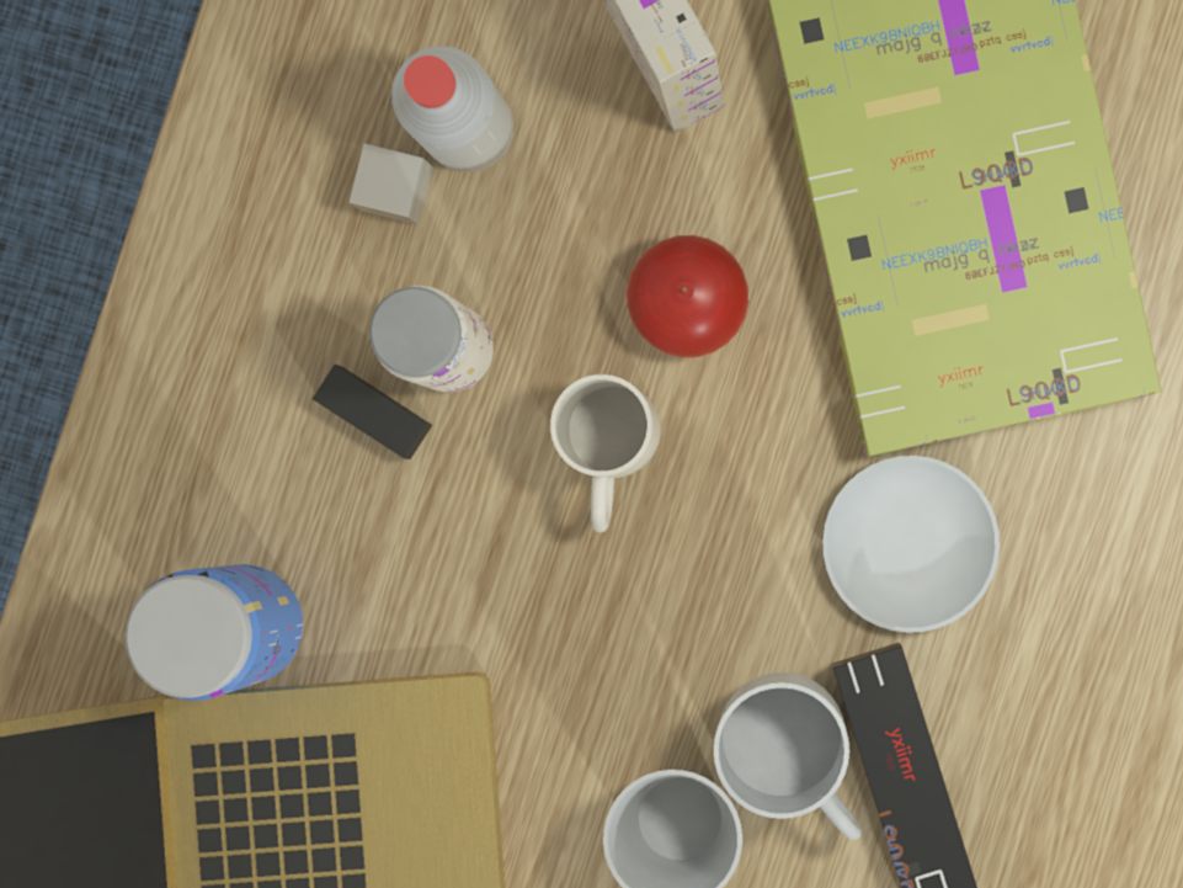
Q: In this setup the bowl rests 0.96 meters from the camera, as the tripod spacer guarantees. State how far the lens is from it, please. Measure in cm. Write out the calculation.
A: Depth = 96.0 cm (your figure)
No estimate is needed, so the answer is 96.0 cm.
